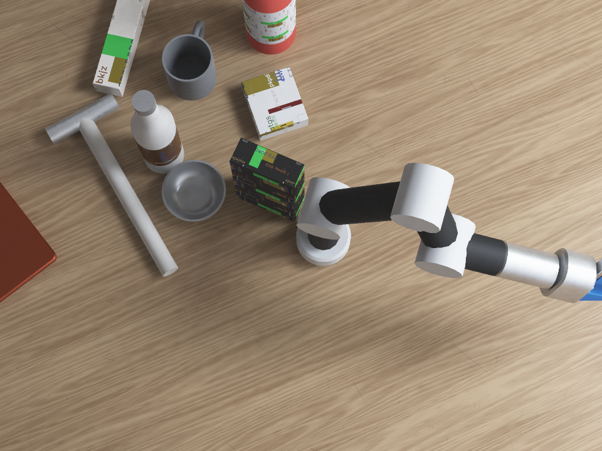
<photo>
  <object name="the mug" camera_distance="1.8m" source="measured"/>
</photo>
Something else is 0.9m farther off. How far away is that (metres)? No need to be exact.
2.7m.
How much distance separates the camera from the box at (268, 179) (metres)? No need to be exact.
1.6m.
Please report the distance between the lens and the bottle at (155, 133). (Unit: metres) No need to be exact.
1.6m.
